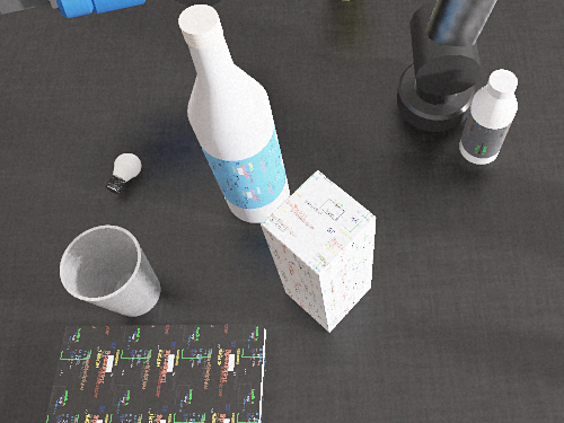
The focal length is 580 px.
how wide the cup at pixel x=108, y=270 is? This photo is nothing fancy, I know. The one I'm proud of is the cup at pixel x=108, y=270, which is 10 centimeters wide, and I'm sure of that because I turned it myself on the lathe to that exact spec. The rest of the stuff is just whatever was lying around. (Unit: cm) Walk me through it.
Real size ~ 10.0 cm (given)
So the width is 10.0 cm.
